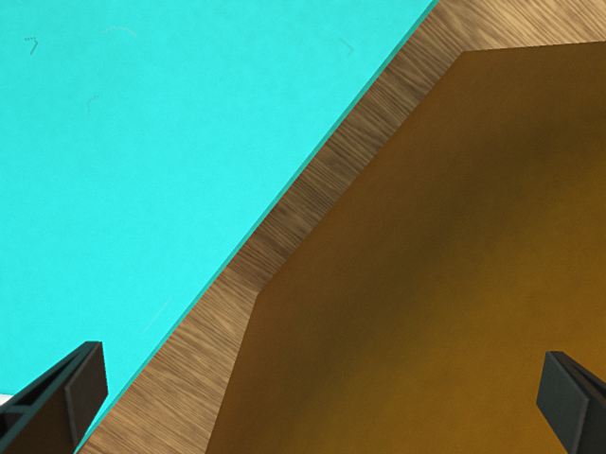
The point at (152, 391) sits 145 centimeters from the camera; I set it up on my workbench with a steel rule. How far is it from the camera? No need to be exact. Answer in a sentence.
Along the camera's viewing axis, the point at (152, 391) is 145 centimeters out.
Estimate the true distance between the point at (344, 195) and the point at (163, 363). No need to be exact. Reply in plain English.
Straight-line distance, the point at (344, 195) to the point at (163, 363): 69 centimeters.
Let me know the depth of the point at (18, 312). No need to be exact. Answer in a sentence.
The camera depth at the point at (18, 312) is 25 centimeters.
